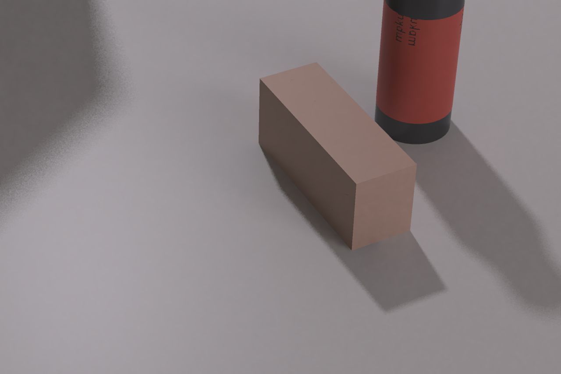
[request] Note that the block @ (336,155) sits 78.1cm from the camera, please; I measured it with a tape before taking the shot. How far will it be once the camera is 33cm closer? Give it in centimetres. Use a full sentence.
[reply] That would be 45.1cm.
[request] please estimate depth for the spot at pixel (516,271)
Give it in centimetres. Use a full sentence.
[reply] The distance between the lens and the spot at pixel (516,271) is 78.1cm.
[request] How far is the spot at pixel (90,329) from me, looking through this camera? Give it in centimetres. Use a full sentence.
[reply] The range from the camera to the spot at pixel (90,329) is 74.1cm.
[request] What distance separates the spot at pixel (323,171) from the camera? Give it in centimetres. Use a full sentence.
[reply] The range from the camera to the spot at pixel (323,171) is 79.5cm.
